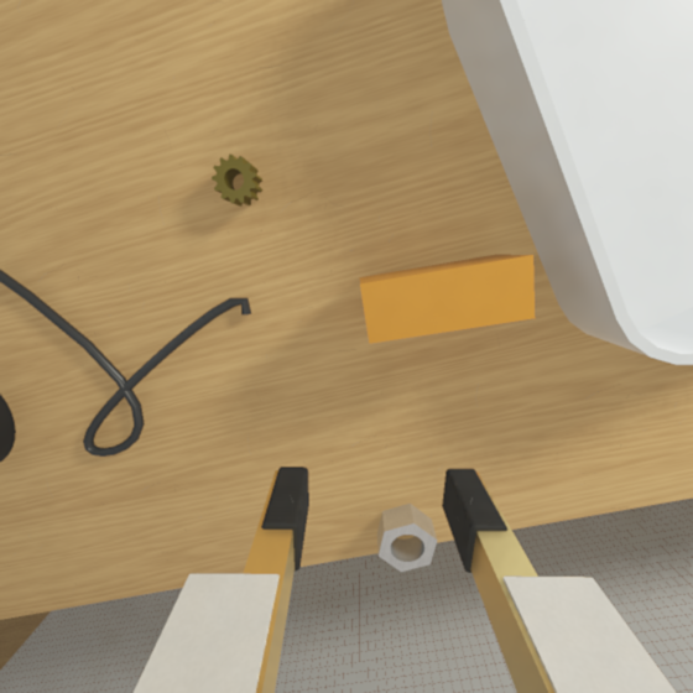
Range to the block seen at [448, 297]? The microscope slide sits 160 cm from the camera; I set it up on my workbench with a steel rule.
17.2 cm
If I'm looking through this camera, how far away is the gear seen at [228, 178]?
19.6 cm
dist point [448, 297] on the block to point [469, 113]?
10.8 cm
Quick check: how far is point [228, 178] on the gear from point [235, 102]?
4.2 cm
